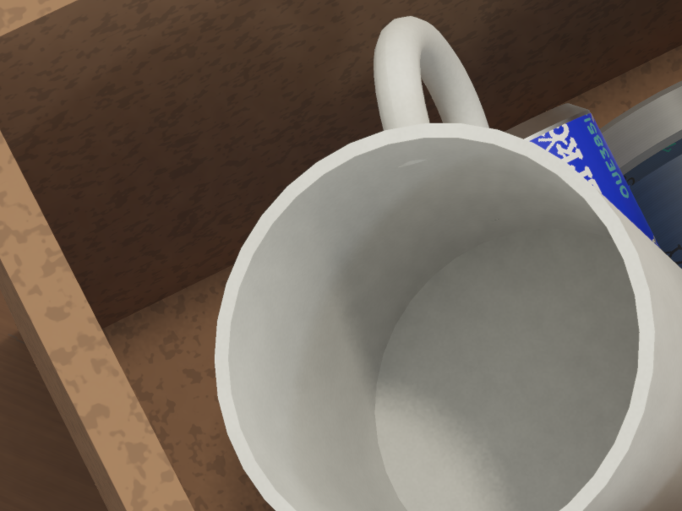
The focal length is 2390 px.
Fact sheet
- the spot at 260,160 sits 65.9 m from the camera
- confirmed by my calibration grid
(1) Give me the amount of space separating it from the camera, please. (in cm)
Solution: Roughly 65.9 cm. The 65.9 m figure must have the wrong number or unit.
